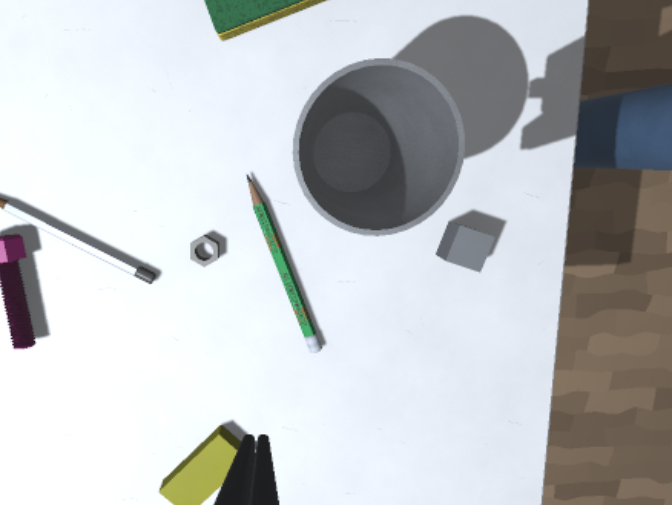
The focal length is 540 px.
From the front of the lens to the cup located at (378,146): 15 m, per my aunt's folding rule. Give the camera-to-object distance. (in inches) Roughly 14.9 inches. The 15 m figure must have the wrong number or unit.
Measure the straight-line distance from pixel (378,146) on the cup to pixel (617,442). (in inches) 48.2 inches
